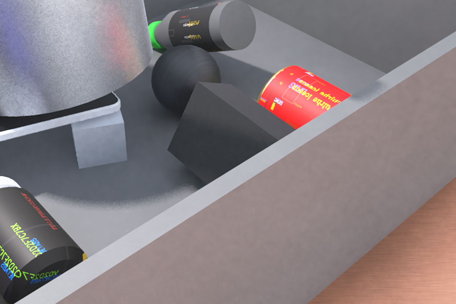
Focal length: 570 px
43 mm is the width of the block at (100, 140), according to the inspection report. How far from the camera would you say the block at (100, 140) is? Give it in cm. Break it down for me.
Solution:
Physical size = 4.3 cm (given)
Edges: (74, 143), (124, 134)
Size in pixels = √((124 - 74)² + (143 - 134)²) = 51 px
Depth = focal length × physical size / size in pixels = 570 × 4.3 / 51 = 48.1 cm
